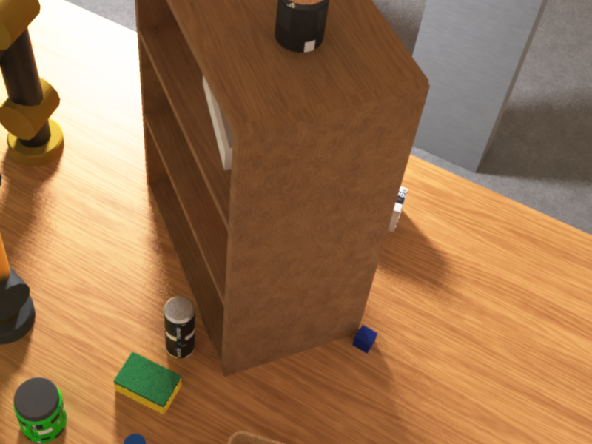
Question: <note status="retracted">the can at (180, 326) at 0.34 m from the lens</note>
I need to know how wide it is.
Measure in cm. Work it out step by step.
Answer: Depth ≈ 152.7 cm
Opposite edges: (164, 327), (194, 327)
Size in pixels = 194 − 164 = 30 px
Focal length ≈ 900 px
True size = depth × size in pixels / focal length = 152.7 × 30 / 900 = 5.1 cm
